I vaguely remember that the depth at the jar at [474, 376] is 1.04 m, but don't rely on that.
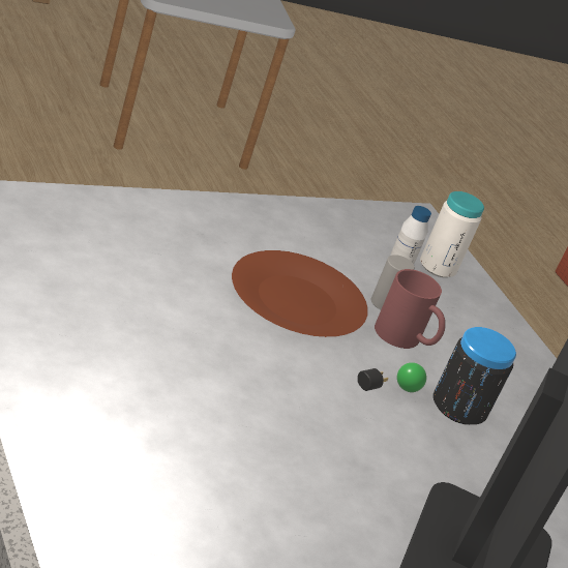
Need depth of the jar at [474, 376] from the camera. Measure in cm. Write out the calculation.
Actual size: about 13.8 cm
Endpoints: (452, 420), (496, 332)
Size in the image = sqrt((496 - 452)^2 + (420 - 332)^2) = 98 px
Focal length: about 1180 px
Depth = focal length * actual size / size in the image = 1180 * 13.8 / 98 = 166.2 cm
